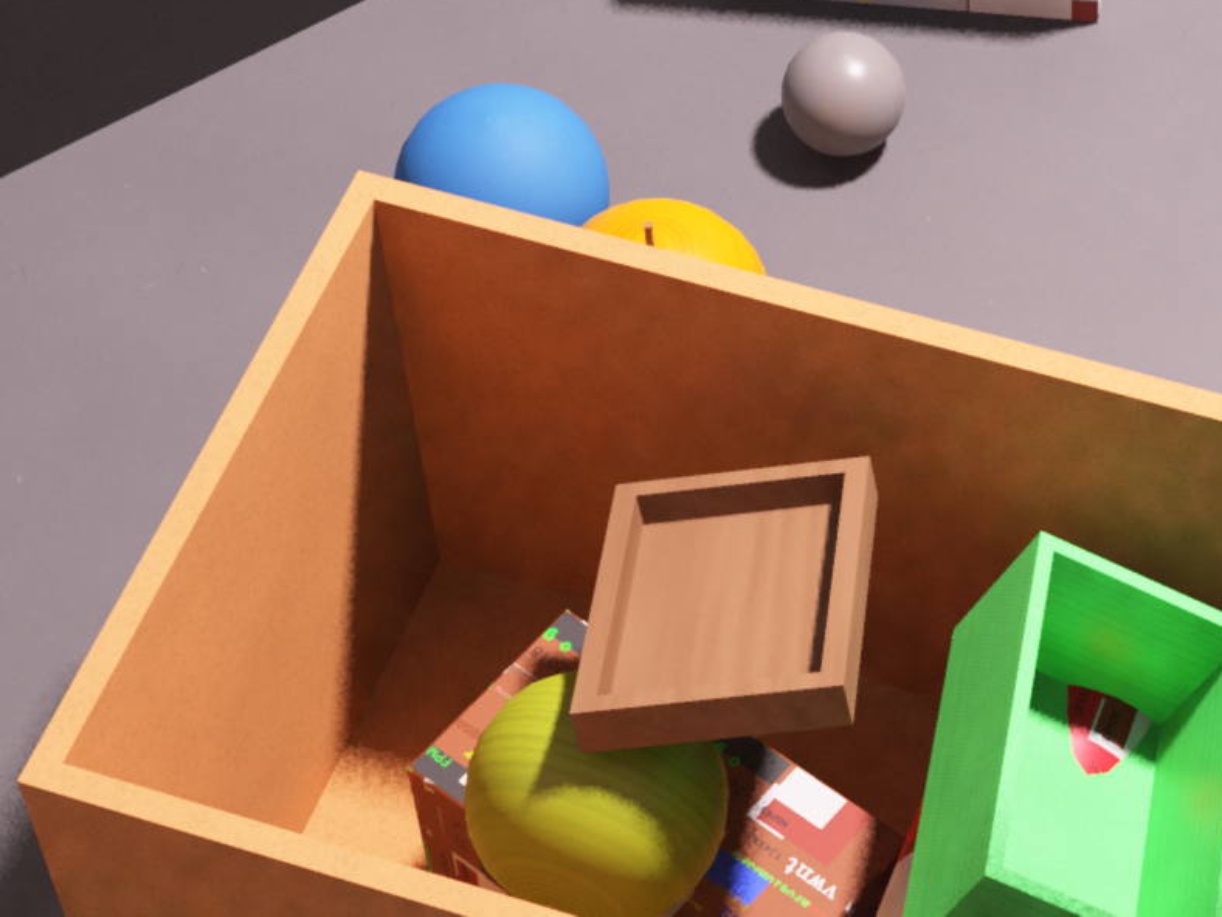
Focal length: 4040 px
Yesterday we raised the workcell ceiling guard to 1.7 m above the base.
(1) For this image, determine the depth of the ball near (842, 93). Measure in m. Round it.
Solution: 1.27 m
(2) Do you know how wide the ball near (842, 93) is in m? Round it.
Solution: 0.04 m
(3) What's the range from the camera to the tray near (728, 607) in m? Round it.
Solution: 1.03 m
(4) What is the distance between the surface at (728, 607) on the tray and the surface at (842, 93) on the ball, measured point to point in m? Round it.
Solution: 0.28 m
